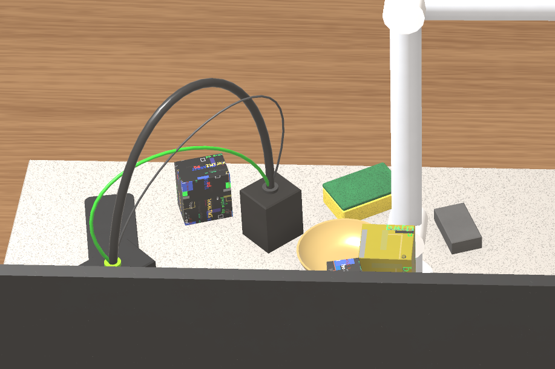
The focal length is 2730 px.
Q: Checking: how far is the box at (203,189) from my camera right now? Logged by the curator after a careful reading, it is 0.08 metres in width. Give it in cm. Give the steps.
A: Actual span ≈ 8.0 cm (given)
Opposite edges: (176, 194), (230, 184)
Span in pixels = √((230 − 176)² + (194 − 184)²) = 55 px
Distance from the camera = focal length × actual span ÷ span in pixels = 2730 × 8.0 ÷ 55 = 397.1 cm
